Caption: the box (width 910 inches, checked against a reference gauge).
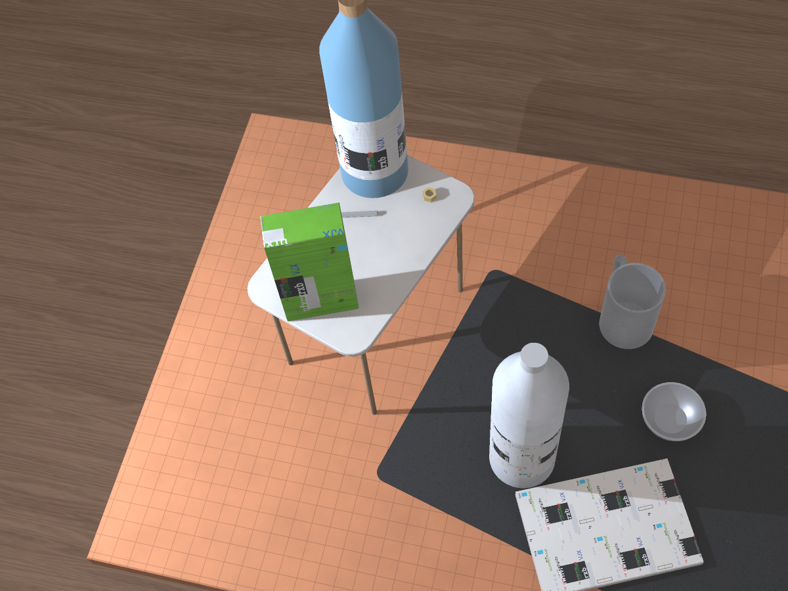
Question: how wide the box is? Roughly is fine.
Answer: About 3 inches, going by the photo. Is 910 inches a typo?

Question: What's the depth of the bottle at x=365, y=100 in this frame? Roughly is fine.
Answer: It's 48 inches away.

